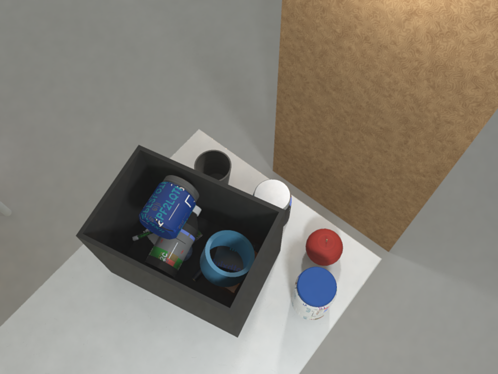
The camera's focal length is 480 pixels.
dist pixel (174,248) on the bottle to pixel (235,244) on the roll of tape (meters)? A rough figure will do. 0.11 m
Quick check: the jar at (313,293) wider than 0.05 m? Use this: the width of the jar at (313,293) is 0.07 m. Yes
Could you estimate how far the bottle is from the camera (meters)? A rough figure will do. 0.84 m
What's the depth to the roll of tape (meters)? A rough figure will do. 0.87 m
